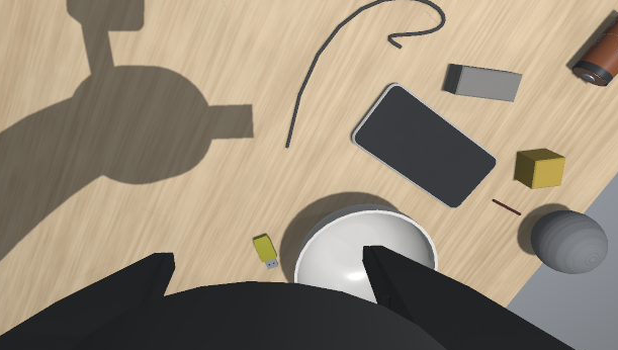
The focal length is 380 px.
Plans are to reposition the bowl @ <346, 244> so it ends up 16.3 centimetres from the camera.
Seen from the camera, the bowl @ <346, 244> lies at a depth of 42.7 centimetres.
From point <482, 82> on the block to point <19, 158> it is 44 centimetres.
